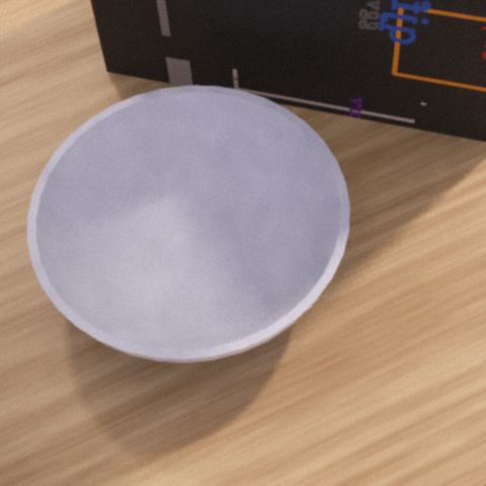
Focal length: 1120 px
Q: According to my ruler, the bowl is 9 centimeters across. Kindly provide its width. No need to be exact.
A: 9 centimeters
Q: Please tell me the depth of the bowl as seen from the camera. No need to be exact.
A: roughly 34 centimeters
